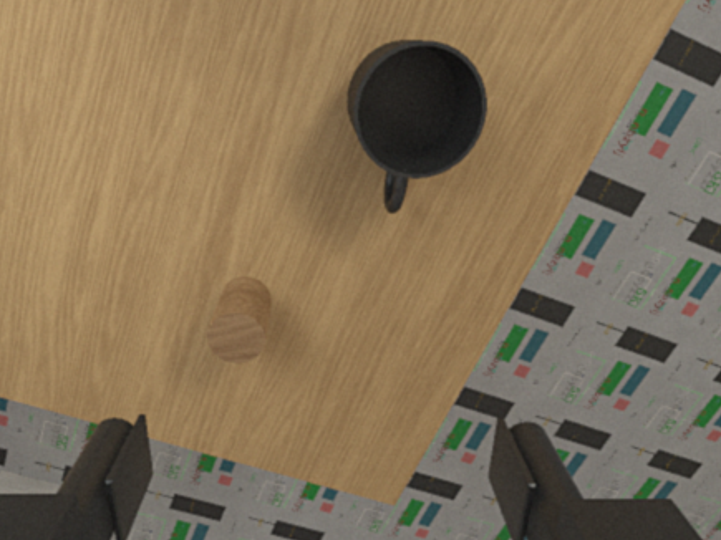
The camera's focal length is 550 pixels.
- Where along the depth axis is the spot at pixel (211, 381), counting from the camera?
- 0.541 m
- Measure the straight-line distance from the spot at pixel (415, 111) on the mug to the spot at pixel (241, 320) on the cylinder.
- 0.221 m
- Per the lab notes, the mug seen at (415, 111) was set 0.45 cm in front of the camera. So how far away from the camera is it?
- 0.45 cm can't be right. It looks like about 0.45 m.
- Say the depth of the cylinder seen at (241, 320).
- 0.436 m
